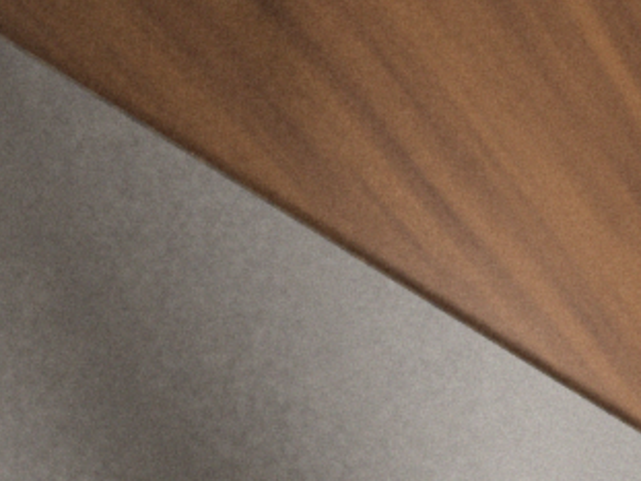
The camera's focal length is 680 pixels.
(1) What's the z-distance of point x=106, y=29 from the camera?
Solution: About 0.124 m
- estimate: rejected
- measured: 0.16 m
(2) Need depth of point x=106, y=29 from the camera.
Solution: 0.16 m
